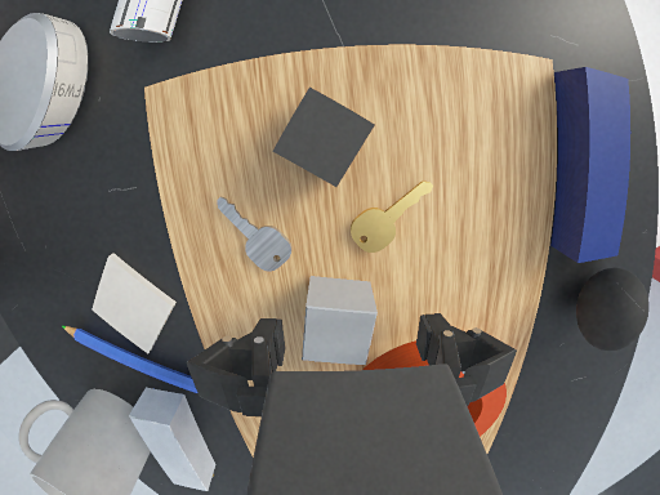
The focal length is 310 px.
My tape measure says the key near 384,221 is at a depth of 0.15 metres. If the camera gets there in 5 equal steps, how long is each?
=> 0.03 metres
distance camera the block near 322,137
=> ~0.113 metres
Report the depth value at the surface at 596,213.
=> ~0.123 metres
